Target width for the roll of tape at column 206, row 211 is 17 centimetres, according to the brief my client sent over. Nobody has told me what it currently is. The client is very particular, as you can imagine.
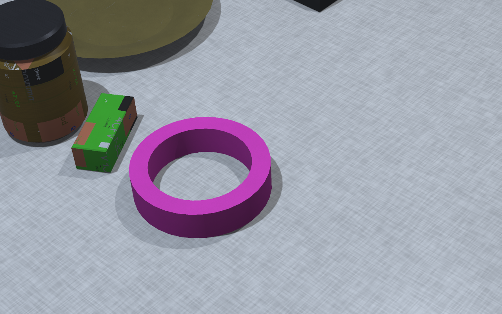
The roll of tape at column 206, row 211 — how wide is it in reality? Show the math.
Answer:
Depth ≈ 64.2 cm
Edges: (130, 183), (271, 171)
Span in pixels = √((271 - 130)² + (183 - 171)²) = 142 px
Focal length ≈ 900 px
Actual span = depth × span in pixels / focal length = 64.2 × 142 / 900 = 10.1 cm
